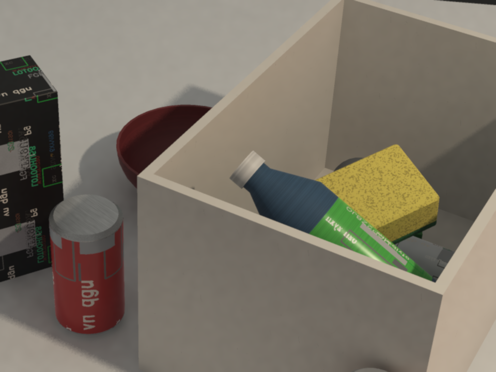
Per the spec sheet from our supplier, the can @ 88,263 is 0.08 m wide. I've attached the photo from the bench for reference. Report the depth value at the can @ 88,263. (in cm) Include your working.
True span ≈ 8.0 cm (as stated)
Edge pixels: (52, 265), (123, 263)
Span in the image = √((123 − 52)² + (265 − 263)²) = 71 px
Focal length ≈ 1130 px
Distance = focal length × true span / span in the image = 1130 × 8.0 / 71 = 127.3 cm
